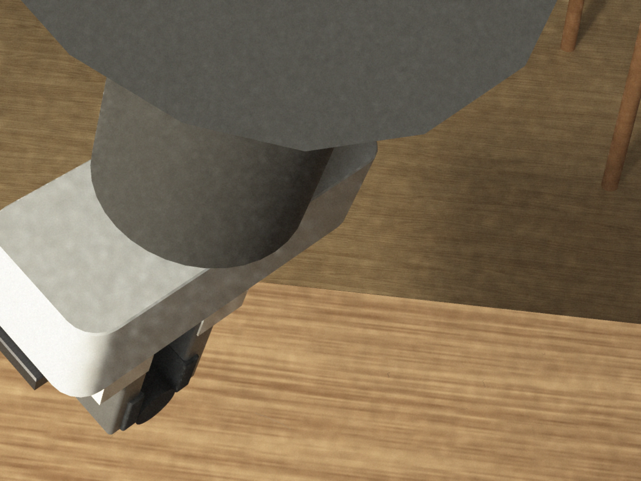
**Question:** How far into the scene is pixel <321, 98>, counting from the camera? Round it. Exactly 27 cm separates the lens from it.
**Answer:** The depth is 27 cm.

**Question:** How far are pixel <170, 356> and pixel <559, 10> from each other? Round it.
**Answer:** Straight line: 268 cm.

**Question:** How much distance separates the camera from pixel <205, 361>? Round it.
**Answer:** 105 cm.

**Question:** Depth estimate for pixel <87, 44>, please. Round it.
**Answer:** It's 28 cm away.

